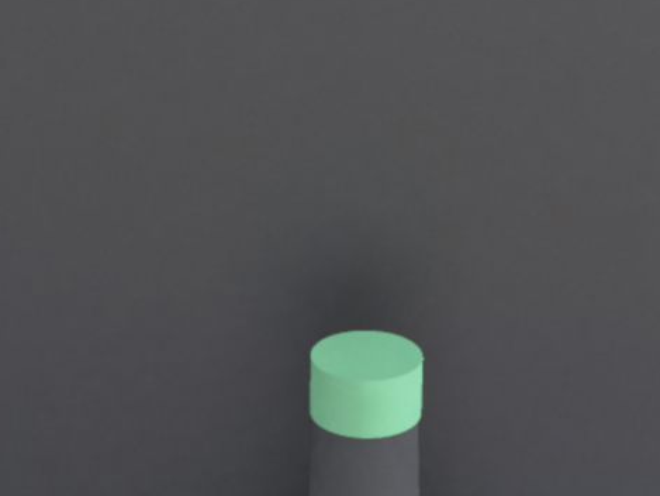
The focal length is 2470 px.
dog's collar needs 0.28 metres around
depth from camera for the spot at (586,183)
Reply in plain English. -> Roughly 0.692 metres from the viewpoint.
